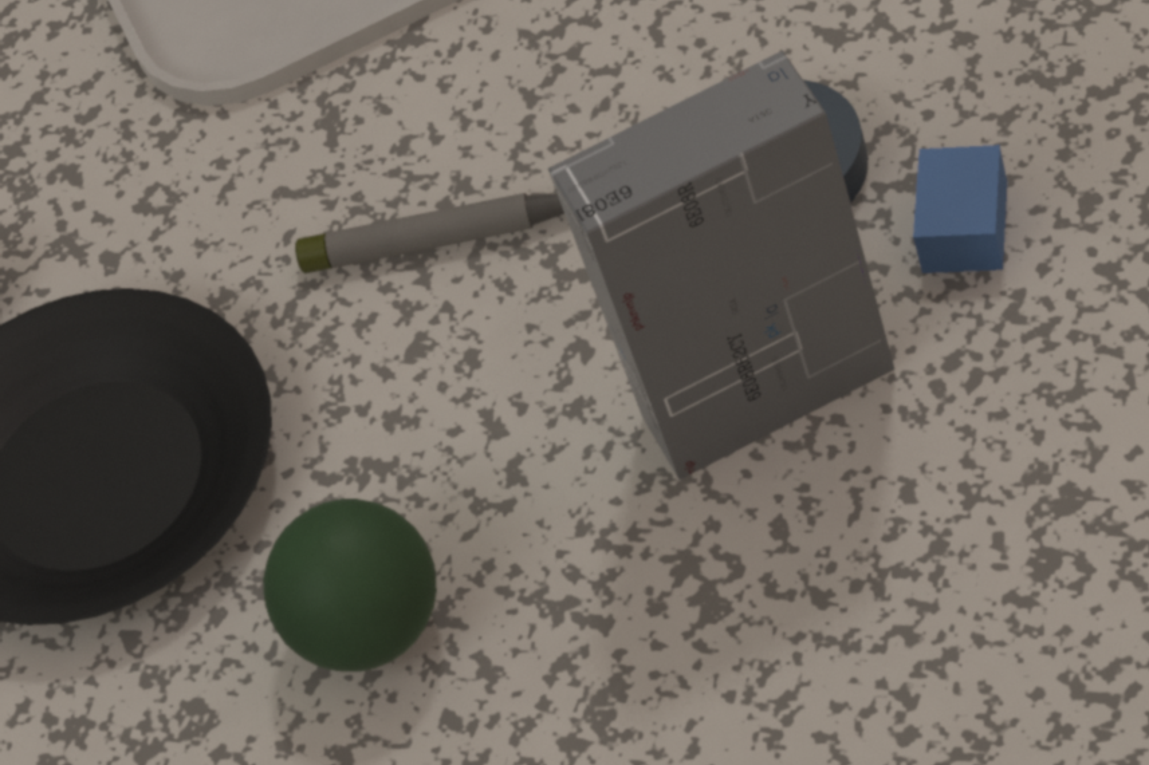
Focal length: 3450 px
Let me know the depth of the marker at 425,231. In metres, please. 1.45 metres
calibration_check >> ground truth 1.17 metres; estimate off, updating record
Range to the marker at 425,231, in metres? 1.17 metres
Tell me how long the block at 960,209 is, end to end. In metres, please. 0.04 metres
